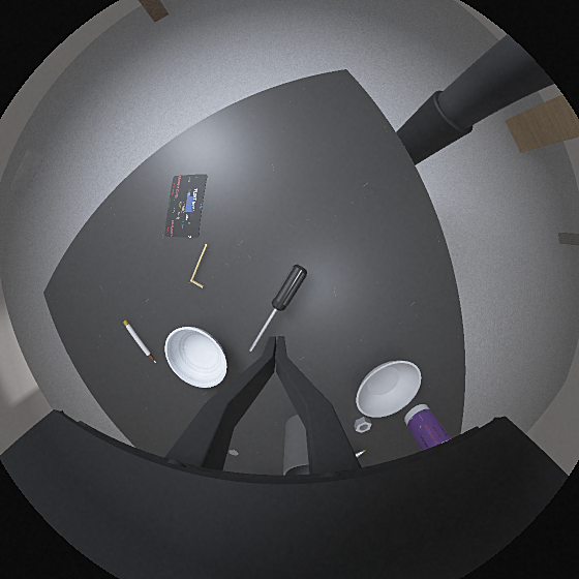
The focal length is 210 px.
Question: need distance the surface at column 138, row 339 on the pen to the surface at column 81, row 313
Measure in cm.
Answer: 18 cm

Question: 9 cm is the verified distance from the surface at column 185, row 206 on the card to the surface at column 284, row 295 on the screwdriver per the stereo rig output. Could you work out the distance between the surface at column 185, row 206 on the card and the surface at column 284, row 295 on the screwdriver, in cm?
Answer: 9 cm

